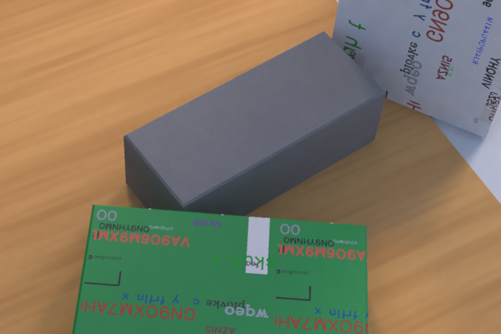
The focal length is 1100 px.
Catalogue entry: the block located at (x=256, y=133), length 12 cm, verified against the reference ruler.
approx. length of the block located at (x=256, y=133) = 12 cm
